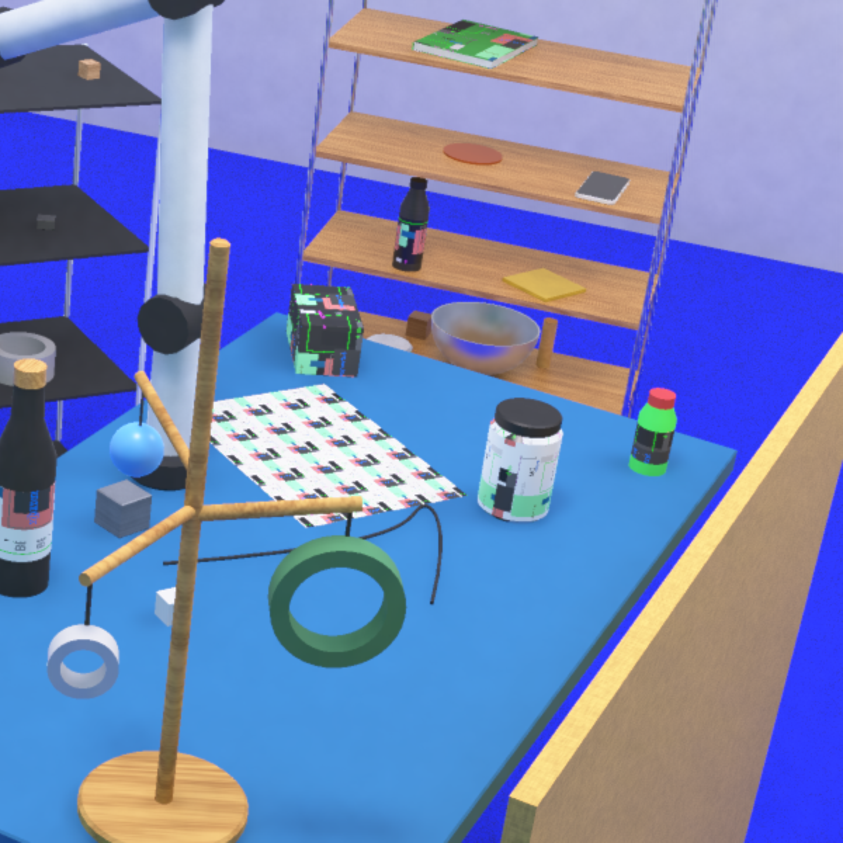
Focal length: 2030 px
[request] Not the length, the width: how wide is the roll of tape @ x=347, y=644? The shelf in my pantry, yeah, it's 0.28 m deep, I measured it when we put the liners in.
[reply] Around 0.1 m.
